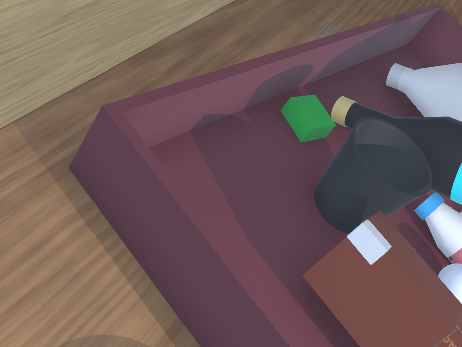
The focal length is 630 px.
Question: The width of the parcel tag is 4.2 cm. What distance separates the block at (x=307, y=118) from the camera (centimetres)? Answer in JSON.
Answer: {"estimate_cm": 64.5}

